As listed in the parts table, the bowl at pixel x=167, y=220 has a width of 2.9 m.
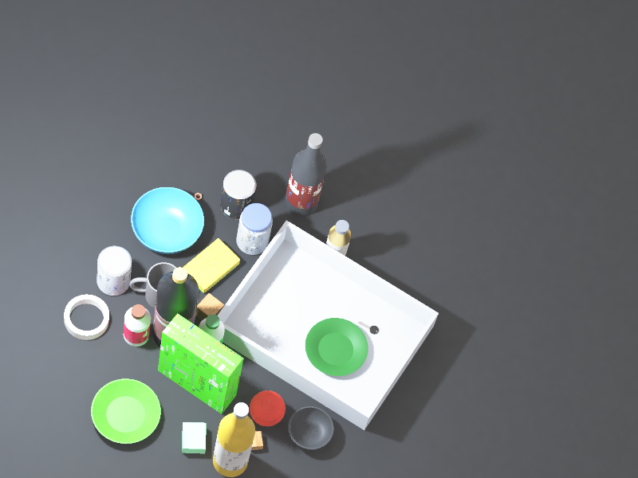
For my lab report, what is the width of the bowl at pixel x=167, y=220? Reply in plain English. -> 2.9 m can't be right. It looks like about 0.16 m.
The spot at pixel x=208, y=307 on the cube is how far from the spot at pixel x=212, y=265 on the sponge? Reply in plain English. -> The distance is about 0.11 m.
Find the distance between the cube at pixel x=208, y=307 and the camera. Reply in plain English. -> Looks like 4.76 m.
